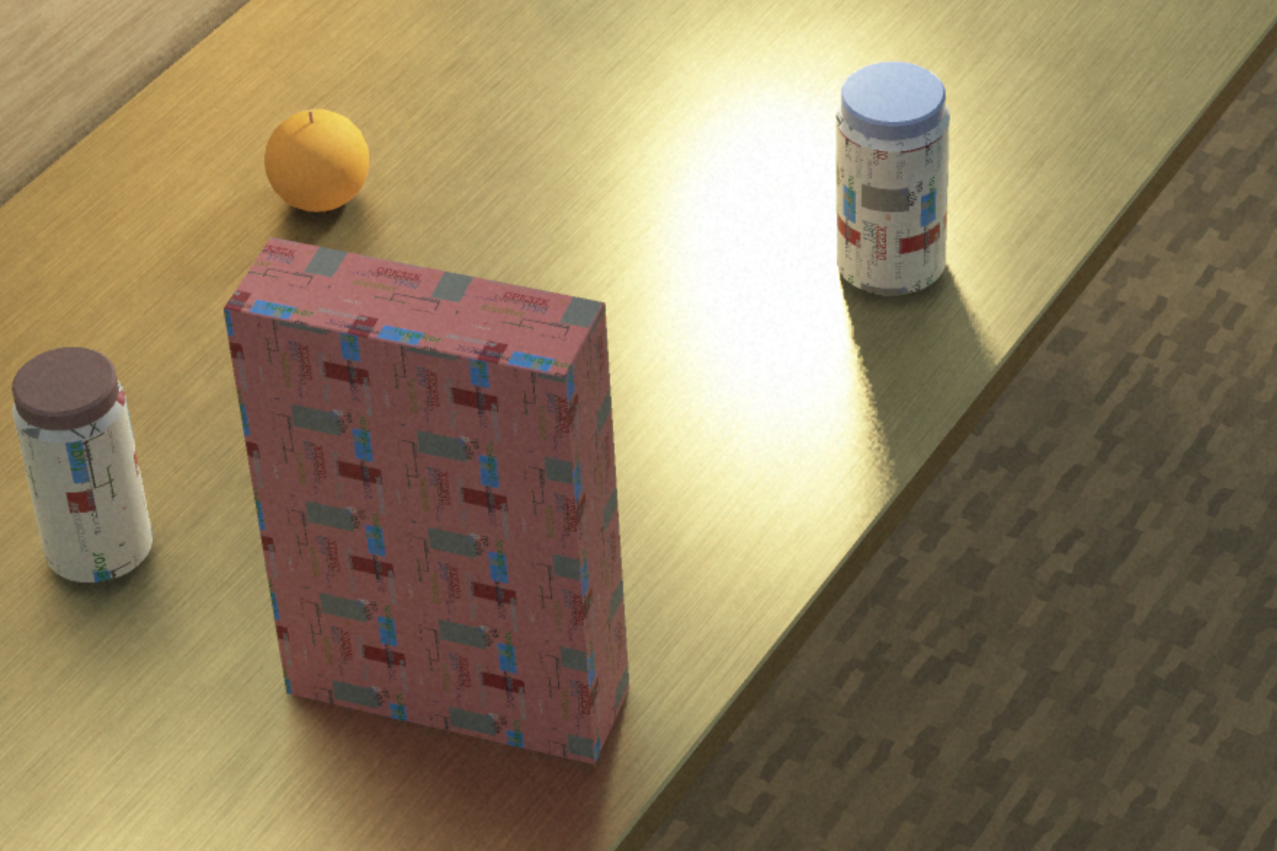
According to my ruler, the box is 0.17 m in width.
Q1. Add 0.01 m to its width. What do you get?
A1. Going by the figure you gave, it's 0.18 m.

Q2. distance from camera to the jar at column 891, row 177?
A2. The jar at column 891, row 177 has a depth from the camera of 1.74 m.

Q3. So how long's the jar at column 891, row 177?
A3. The overall length of the jar at column 891, row 177 works out to 0.13 m.

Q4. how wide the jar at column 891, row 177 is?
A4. Measured across, the jar at column 891, row 177 comes to 0.06 m.

